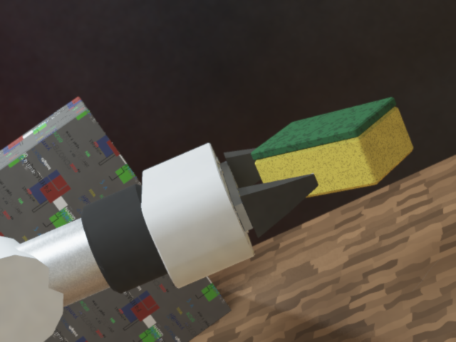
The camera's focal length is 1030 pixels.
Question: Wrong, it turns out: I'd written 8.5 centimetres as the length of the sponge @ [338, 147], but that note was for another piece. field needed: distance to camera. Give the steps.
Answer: True size ≈ 10.0 cm
Endpoints: (259, 171), (407, 134)
Size in pixels = √((407 − 259)² + (171 − 134)²) = 153 px
Distance = focal length × true size ÷ size in pixels = 1030 × 10.0 ÷ 153 = 67.3 cm
